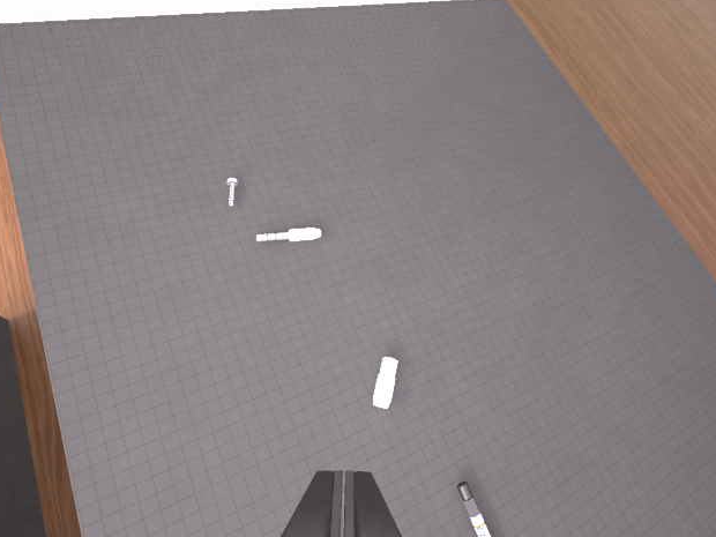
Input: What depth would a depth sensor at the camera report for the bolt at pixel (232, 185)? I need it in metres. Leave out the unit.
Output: 0.377
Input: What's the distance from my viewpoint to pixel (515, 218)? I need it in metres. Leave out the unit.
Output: 0.457
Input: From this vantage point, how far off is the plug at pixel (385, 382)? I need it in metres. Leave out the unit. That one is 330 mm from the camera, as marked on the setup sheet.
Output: 0.33
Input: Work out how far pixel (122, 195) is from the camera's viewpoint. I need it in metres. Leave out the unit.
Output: 0.352
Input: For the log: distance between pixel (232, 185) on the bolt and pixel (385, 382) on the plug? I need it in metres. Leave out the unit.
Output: 0.226
